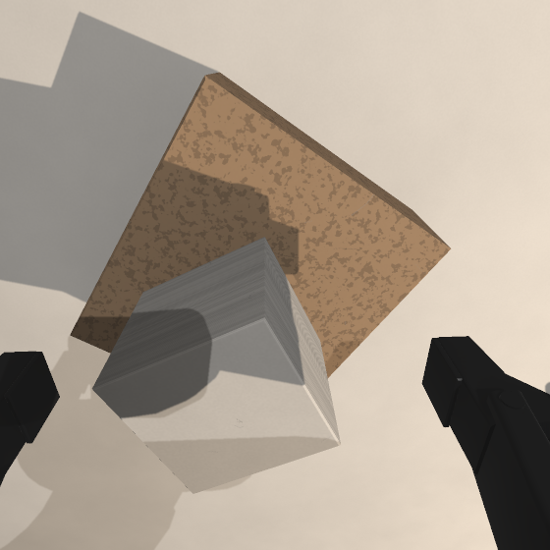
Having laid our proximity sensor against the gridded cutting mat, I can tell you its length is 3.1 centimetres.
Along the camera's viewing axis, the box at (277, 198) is 12.5 centimetres out.
